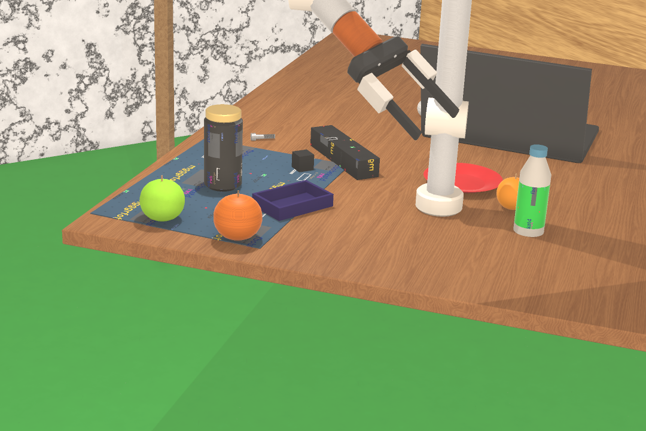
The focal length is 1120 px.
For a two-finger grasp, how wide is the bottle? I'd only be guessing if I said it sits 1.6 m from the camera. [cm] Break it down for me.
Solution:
Depth ≈ 193.4 cm
Endpoints: (518, 188), (548, 192)
Span in pixels = √((548 − 518)² + (192 − 188)²) = 30 px
Physical span = depth × span in pixels / focal length = 193.4 × 30 / 1120 = 5.2 cm
